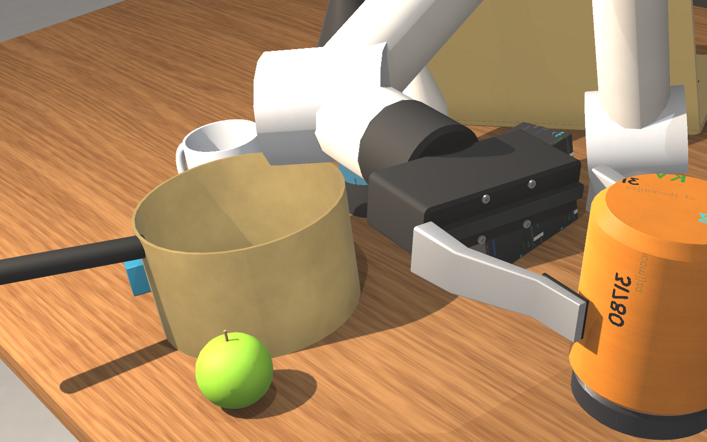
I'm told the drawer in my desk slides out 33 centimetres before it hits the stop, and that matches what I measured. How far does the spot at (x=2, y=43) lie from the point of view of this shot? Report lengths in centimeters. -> roughly 205.6cm
